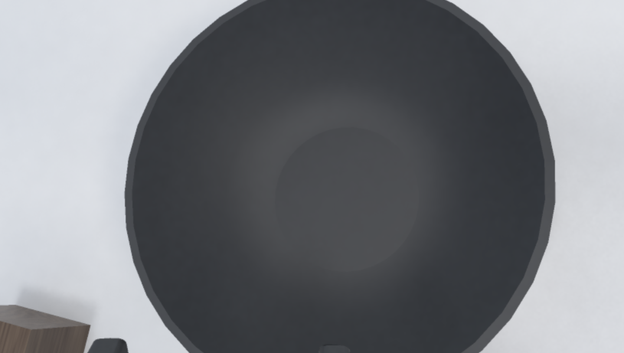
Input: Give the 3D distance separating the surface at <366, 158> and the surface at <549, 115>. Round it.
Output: 7 cm
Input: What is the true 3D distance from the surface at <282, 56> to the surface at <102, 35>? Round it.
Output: 10 cm
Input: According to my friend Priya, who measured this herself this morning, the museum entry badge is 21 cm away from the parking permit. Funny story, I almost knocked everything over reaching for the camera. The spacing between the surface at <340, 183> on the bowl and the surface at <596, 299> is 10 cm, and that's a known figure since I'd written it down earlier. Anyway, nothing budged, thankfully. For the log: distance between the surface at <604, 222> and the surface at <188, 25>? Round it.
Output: 19 cm
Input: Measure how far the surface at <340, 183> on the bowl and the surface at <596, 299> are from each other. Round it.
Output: 10 cm
